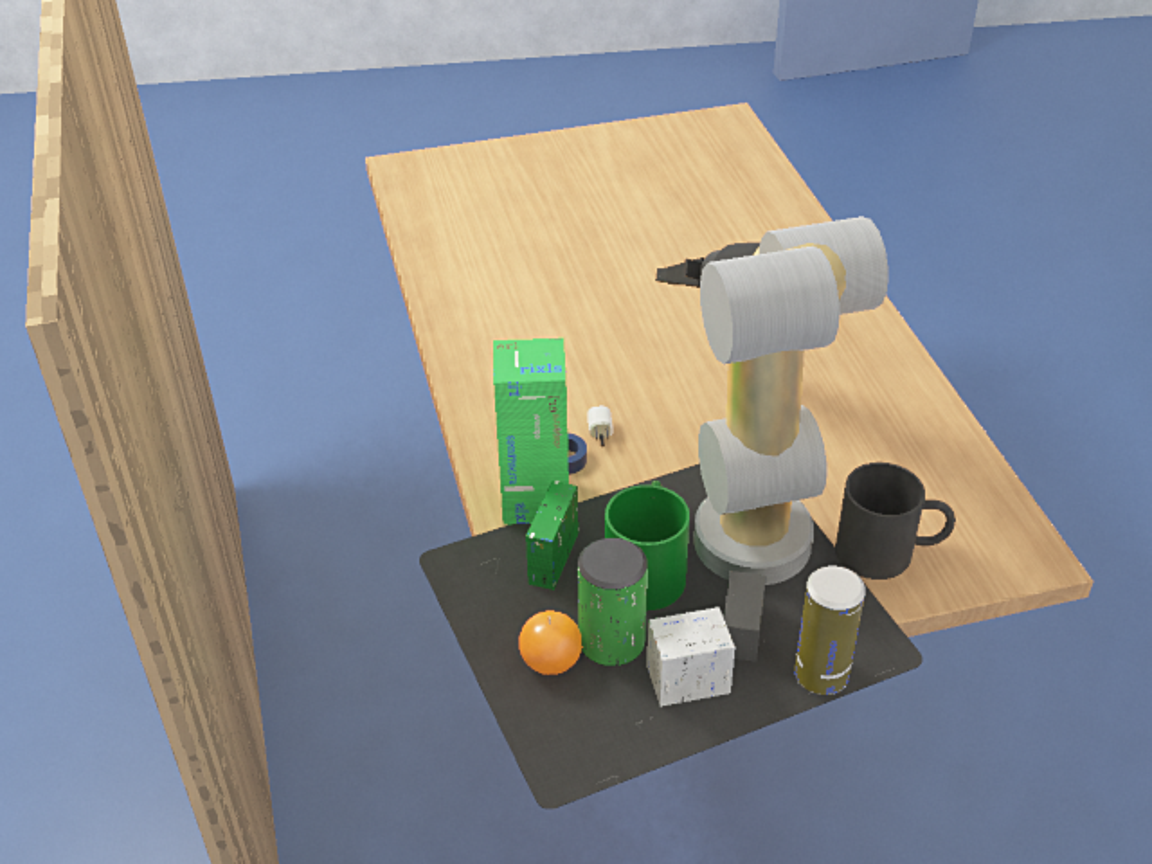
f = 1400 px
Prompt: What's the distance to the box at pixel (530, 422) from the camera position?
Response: 1.44 meters.

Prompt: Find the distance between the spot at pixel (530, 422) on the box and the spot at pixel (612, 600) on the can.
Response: 0.22 meters.

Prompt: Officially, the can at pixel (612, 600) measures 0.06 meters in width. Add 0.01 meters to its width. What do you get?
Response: 0.07 meters.

